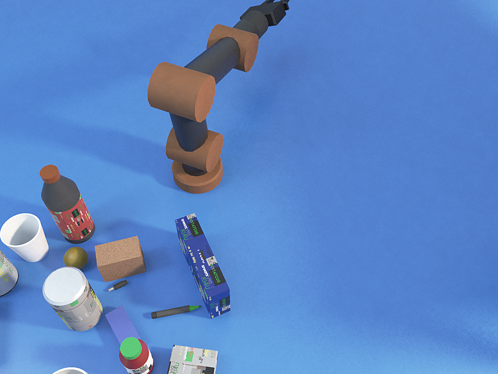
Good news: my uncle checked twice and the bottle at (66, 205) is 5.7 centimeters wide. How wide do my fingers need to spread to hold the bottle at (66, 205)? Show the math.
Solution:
True size = 5.7 cm (given)
No estimate is needed, so the answer is 5.7 cm.
